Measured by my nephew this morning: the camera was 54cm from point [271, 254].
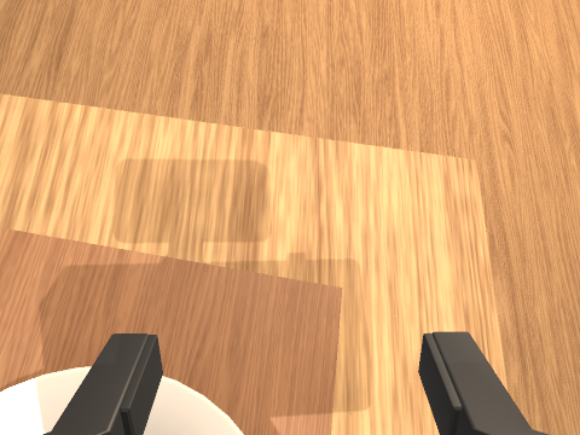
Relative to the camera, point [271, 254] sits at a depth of 54cm.
